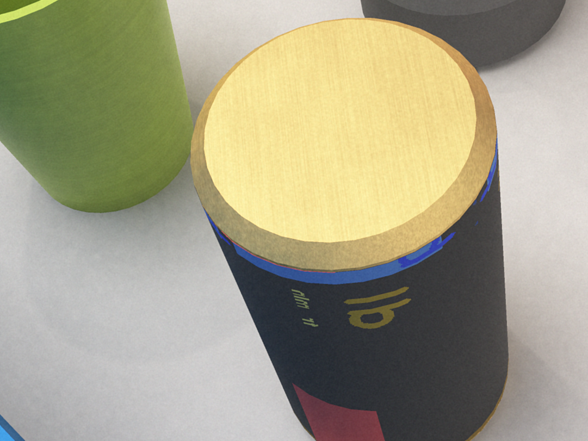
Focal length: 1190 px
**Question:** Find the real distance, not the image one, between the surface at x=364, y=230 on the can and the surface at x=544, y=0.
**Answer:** 184 millimeters

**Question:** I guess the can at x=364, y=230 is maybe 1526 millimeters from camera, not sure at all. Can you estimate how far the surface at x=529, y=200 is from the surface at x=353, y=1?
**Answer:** 107 millimeters

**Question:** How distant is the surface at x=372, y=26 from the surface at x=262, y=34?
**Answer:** 172 millimeters

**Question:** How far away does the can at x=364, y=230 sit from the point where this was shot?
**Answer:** 235 millimeters

